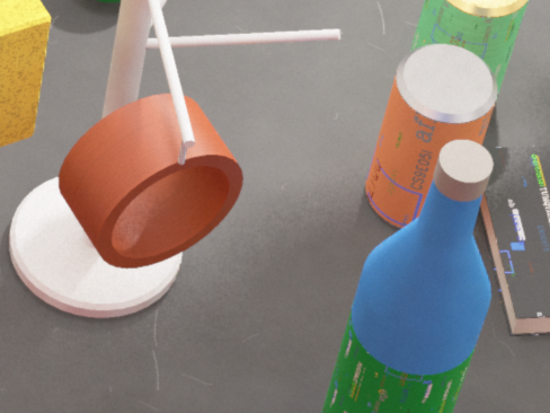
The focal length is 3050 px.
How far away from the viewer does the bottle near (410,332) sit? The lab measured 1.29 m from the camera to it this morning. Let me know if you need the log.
1.29 m
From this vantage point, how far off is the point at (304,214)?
1.5 m
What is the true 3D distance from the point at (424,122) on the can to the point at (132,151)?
0.22 m
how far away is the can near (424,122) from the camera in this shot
1.44 m
